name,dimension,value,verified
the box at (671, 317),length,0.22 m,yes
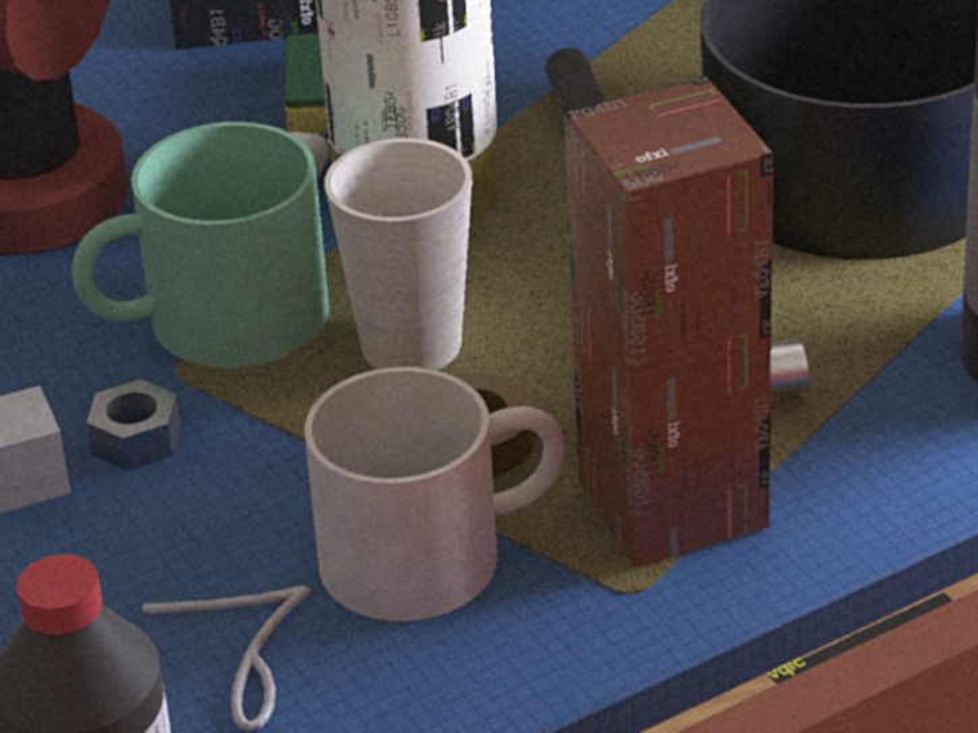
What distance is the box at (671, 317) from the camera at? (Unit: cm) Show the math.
Actual span ≈ 22.0 cm, as given
Edge pixels: (666, 87), (684, 552)
Apparent span = √((684 - 666)² + (552 - 87)²) = 465 px
Focal length ≈ 3000 px
Distance from the camera = focal length · actual span / apparent span = 3000 · 22.0 / 465 = 141.9 cm
